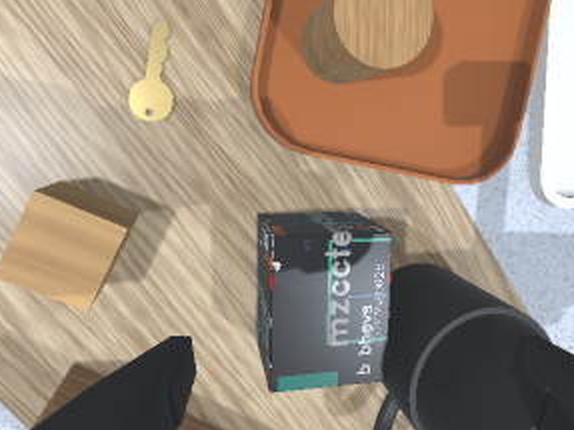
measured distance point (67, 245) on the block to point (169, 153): 68 mm
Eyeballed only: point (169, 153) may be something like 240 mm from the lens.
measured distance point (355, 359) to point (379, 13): 154 mm
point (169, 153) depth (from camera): 255 mm
